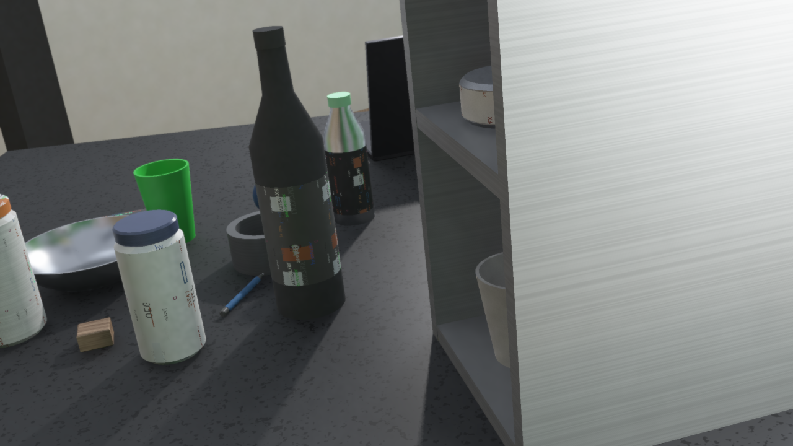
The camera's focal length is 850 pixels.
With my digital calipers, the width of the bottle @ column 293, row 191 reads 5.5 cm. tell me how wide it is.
5.5 cm
